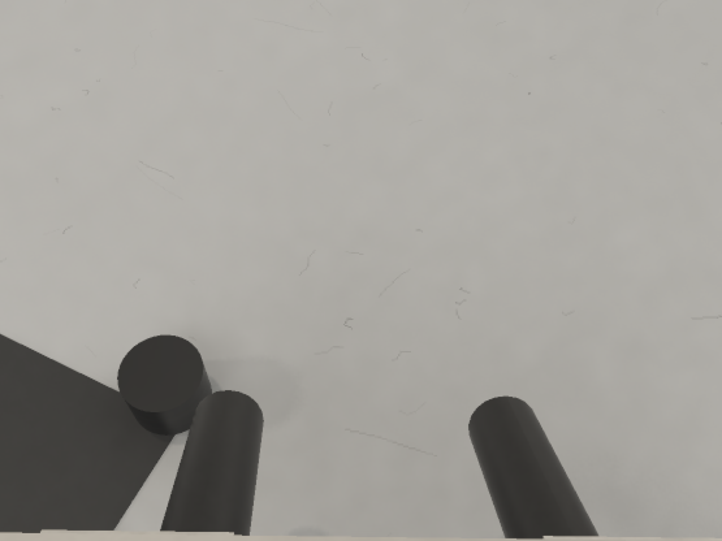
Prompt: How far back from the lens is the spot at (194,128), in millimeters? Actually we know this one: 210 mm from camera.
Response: 210

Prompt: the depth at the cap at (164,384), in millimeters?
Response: 150

